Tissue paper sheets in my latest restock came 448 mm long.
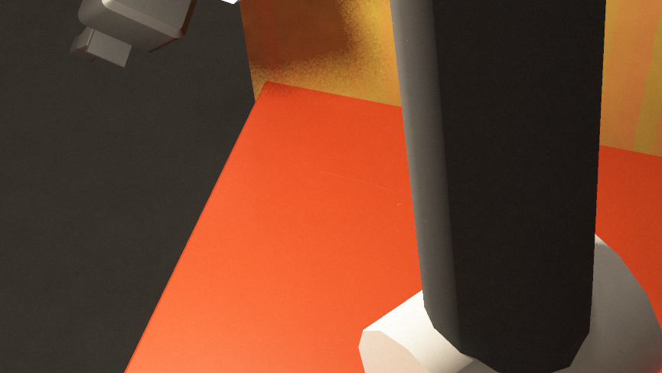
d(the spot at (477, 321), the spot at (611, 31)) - 342 mm
